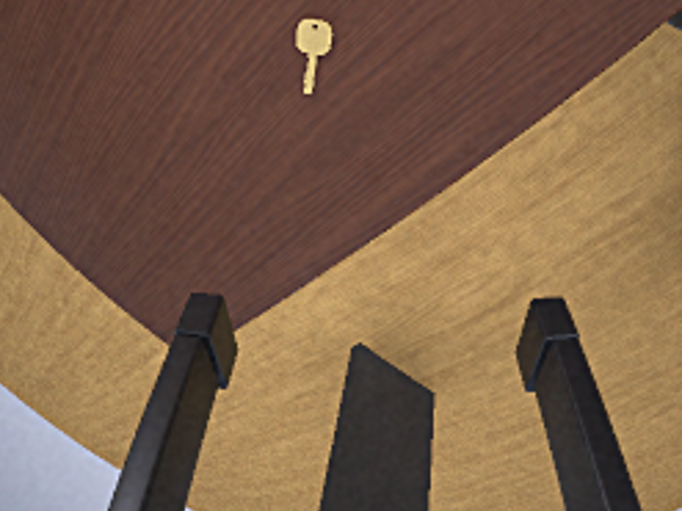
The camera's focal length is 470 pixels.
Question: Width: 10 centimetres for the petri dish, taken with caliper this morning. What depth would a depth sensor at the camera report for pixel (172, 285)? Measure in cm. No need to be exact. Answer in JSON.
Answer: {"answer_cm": 53}

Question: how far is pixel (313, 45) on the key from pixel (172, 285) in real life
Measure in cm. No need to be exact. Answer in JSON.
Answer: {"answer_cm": 33}

